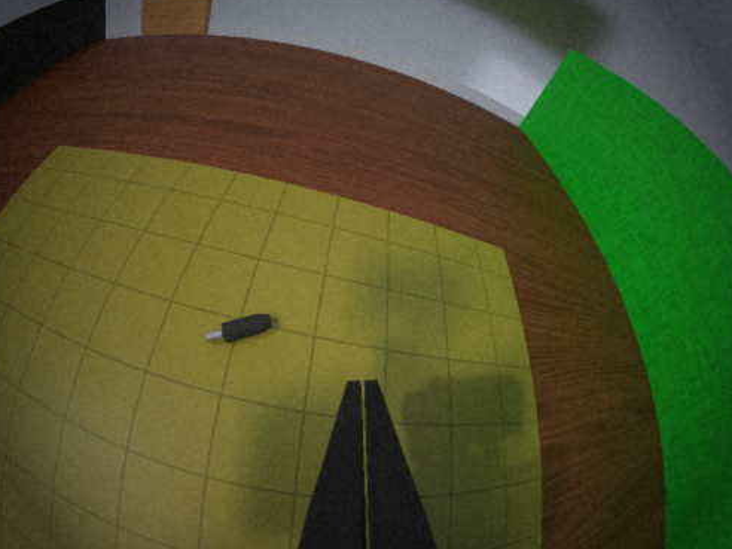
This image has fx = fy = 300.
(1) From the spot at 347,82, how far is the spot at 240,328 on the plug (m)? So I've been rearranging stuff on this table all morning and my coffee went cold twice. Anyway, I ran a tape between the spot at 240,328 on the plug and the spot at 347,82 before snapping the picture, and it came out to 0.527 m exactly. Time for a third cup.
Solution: 0.527 m
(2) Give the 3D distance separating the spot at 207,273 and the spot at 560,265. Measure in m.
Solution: 0.437 m
